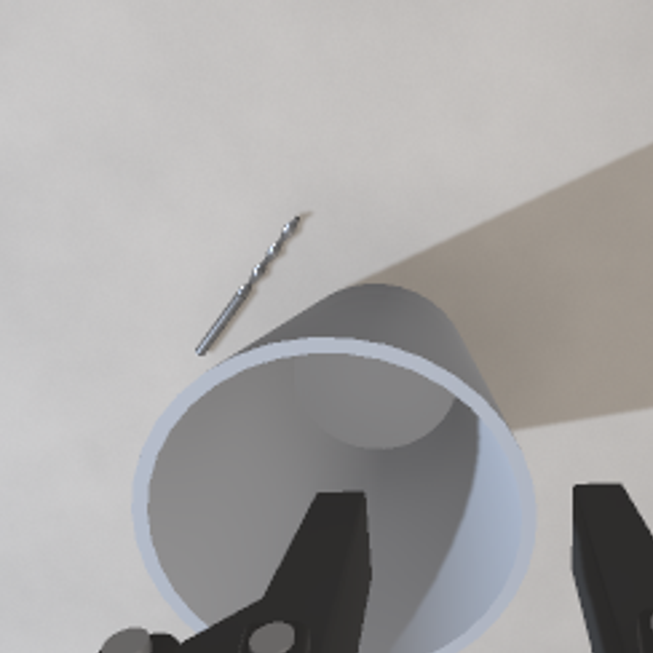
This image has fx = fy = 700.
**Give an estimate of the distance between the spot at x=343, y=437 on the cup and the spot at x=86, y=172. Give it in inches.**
Roughly 4.1 inches in a straight line.

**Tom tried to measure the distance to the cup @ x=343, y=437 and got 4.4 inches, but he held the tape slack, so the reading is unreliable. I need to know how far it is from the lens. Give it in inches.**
Roughly 8.7 inches from the viewpoint.

